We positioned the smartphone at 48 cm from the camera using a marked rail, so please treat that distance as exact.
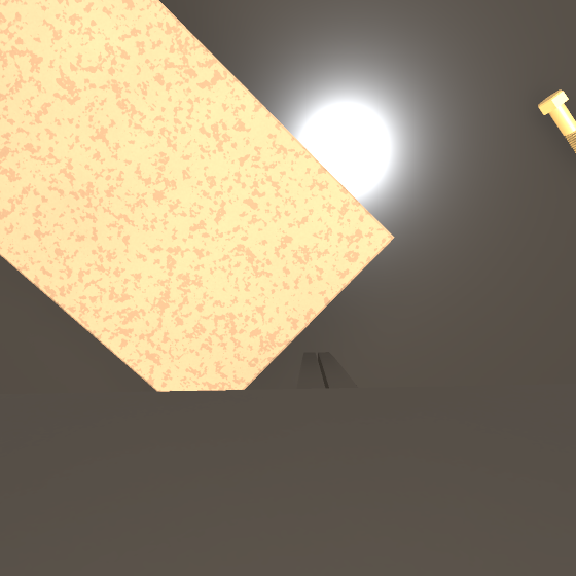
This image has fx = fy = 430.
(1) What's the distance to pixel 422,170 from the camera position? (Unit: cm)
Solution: 18 cm
